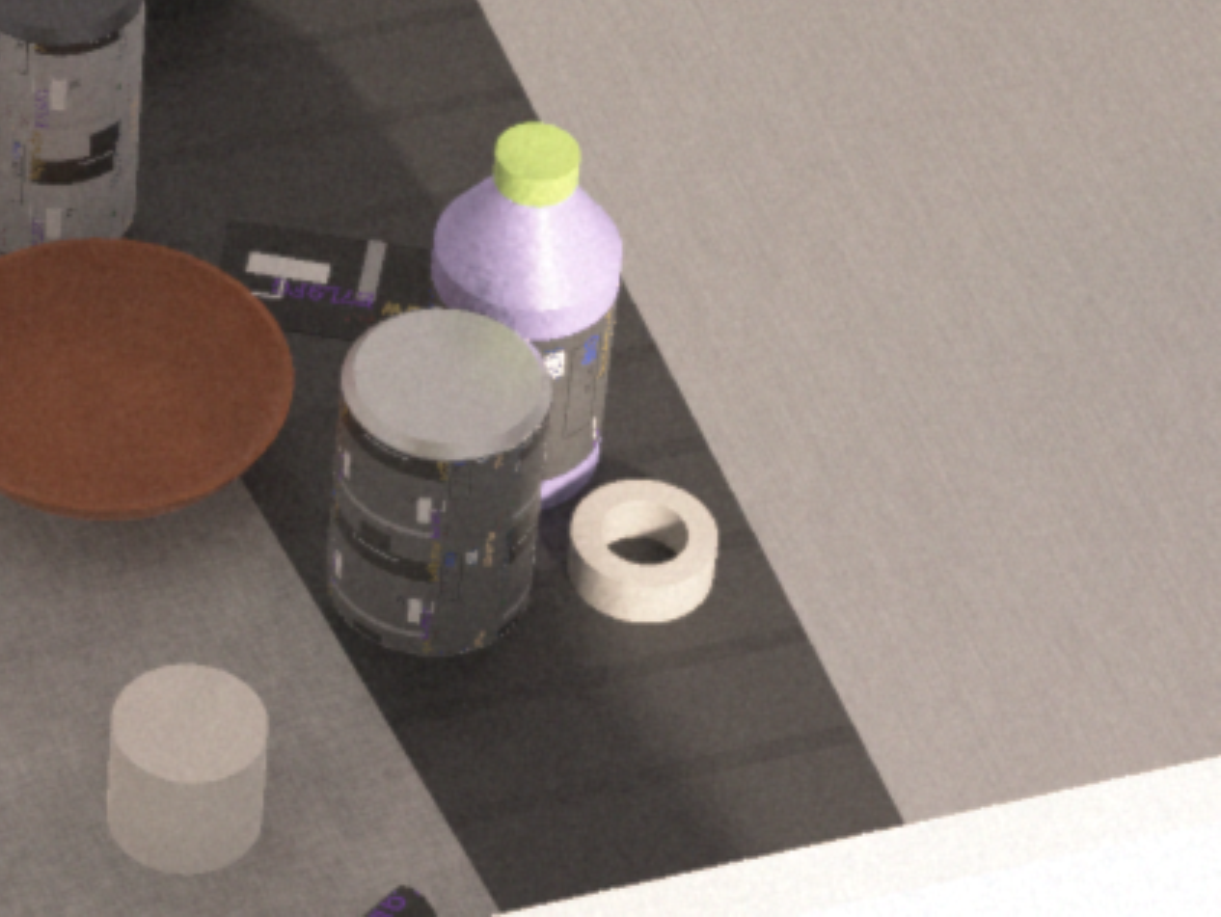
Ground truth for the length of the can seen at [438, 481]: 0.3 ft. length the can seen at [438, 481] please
0.3 ft
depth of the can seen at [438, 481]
5.6 ft
